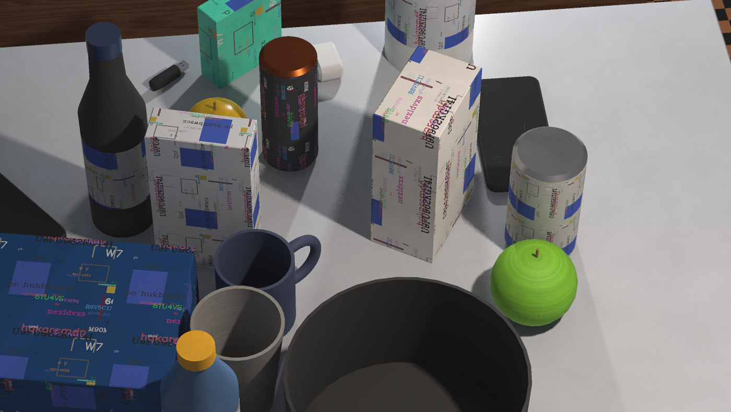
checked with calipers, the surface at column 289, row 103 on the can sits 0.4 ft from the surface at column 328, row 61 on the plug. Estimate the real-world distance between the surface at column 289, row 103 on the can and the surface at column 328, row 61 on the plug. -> 0.4 ft
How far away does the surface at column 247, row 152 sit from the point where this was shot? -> ~4.5 ft
